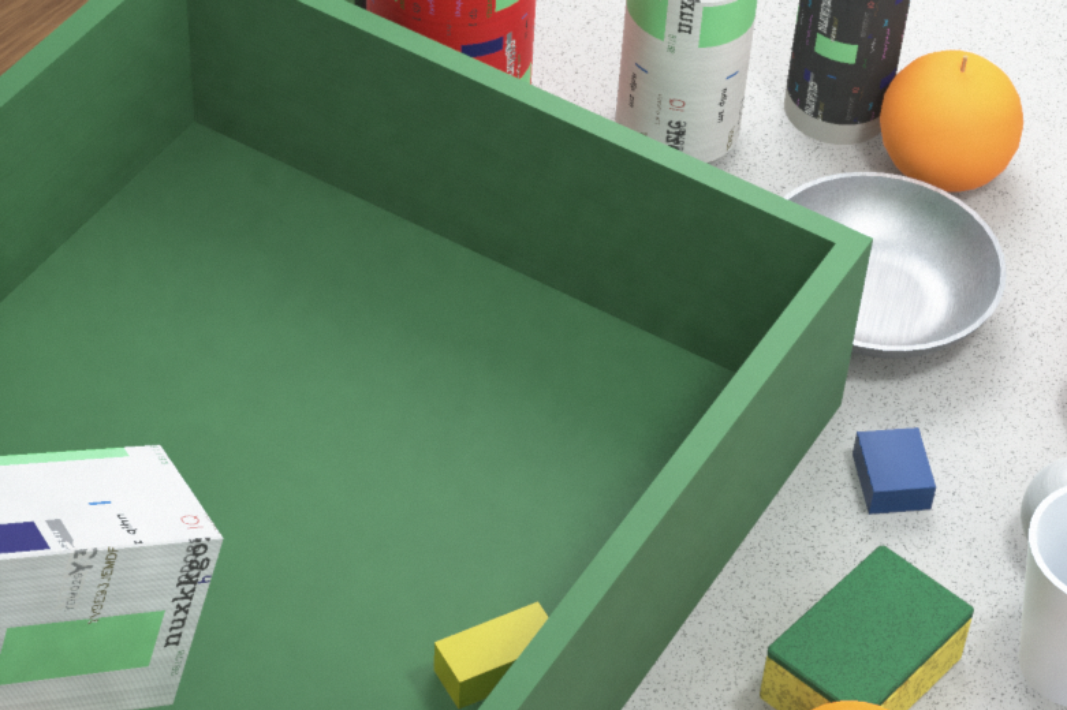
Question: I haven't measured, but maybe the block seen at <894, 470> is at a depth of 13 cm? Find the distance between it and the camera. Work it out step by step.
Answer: Physical span ≈ 3.6 cm
Edges: (858, 473), (929, 468)
Span in pixels = sqrt((929 - 858)^2 + (473 - 468)^2) = 71 px
Focal length ≈ 2770 px
Distance from the camera = focal length * physical span / span in pixels = 2770 * 3.6 / 71 = 140.5 cm
